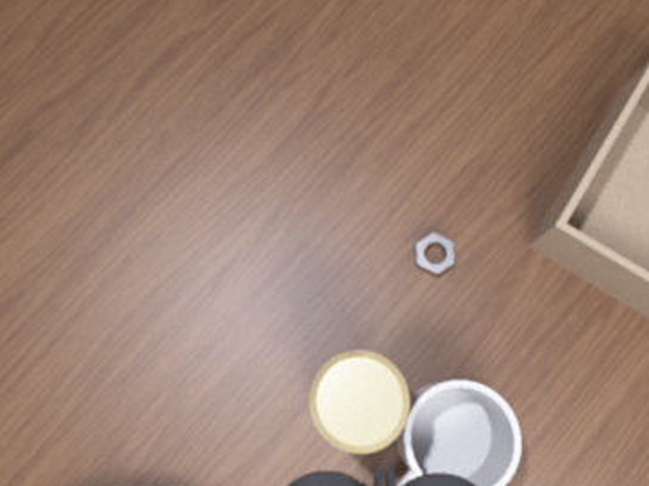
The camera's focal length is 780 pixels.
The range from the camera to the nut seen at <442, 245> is 55.6 cm.
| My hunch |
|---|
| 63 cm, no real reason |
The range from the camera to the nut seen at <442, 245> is 55.6 cm.
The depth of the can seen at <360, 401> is 41.5 cm.
